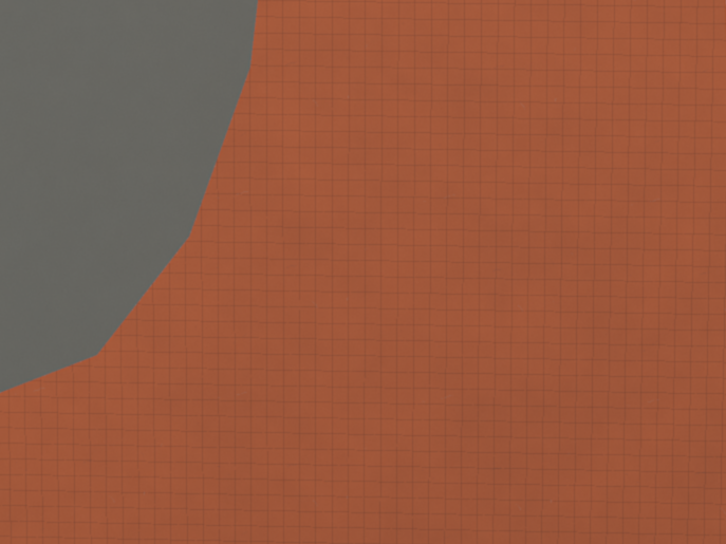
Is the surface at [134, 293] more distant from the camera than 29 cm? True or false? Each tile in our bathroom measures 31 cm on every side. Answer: True.
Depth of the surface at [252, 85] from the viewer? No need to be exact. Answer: 339 cm.
